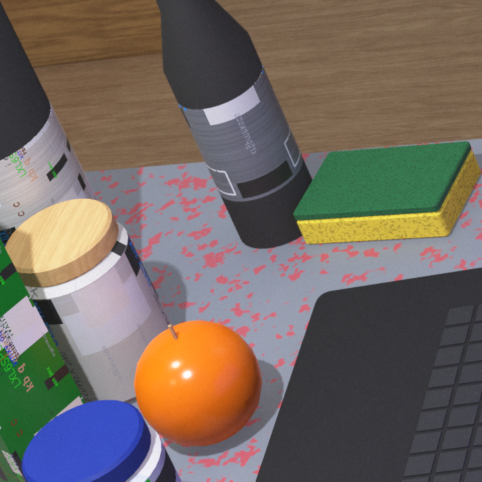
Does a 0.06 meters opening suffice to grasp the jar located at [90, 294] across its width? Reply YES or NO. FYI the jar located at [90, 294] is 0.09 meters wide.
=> NO
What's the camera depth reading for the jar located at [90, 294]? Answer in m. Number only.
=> 2.05
